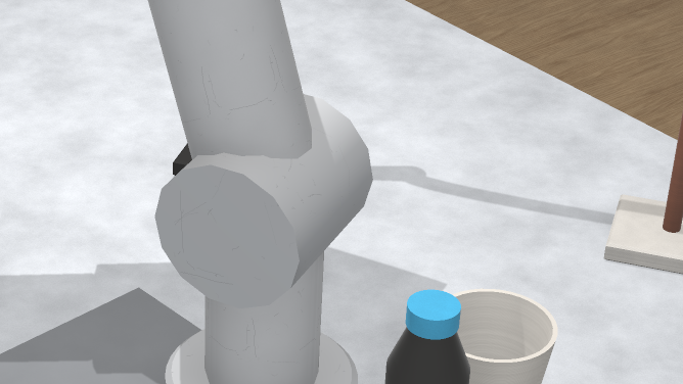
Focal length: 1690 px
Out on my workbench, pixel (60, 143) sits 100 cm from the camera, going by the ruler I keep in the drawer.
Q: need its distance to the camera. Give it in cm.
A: 100 cm
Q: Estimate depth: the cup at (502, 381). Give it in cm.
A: 74.5 cm
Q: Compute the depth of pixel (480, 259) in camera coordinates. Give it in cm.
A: 91.3 cm
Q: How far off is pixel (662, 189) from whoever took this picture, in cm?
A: 98.4 cm
